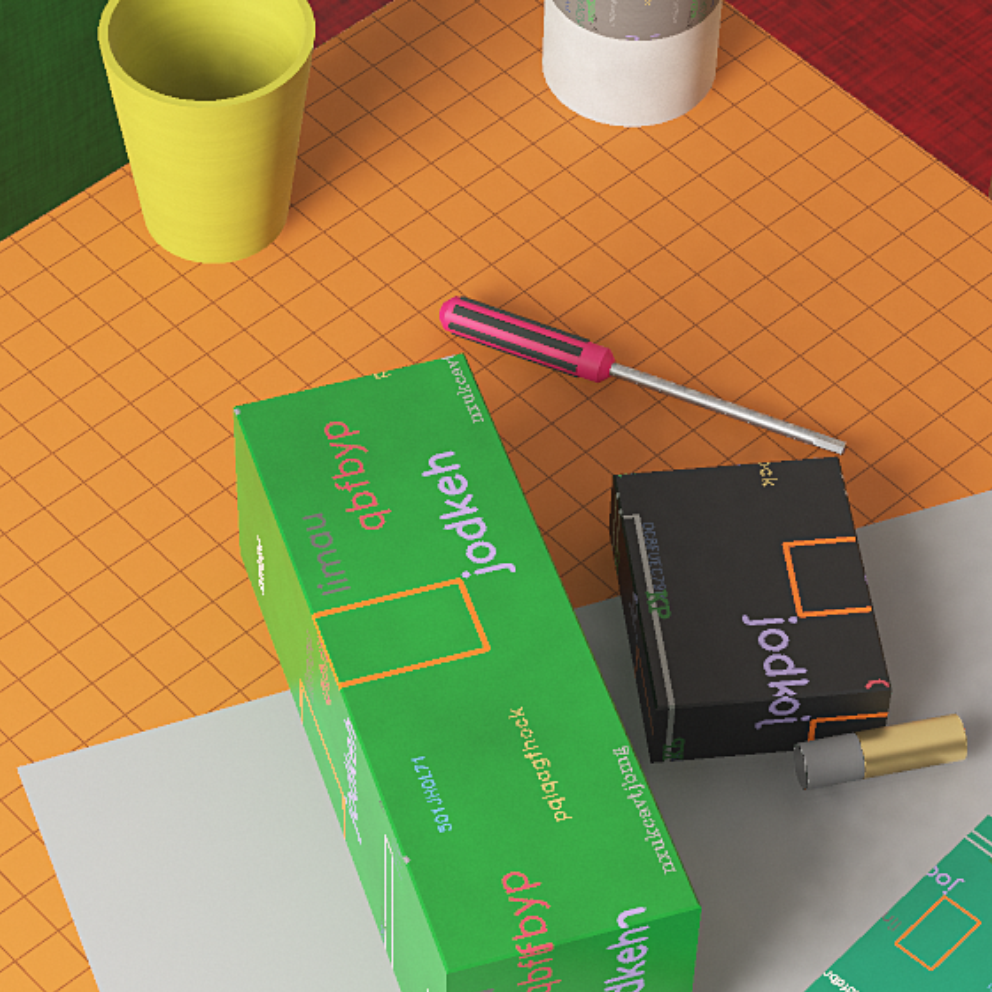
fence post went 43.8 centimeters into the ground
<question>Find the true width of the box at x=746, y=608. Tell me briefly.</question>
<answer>Close to 7.5 centimeters.</answer>
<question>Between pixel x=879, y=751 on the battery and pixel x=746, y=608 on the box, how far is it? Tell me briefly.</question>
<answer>Straight line: 5.9 centimeters.</answer>
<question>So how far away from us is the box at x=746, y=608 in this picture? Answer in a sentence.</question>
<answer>I'd estimate 118.8 centimeters.</answer>
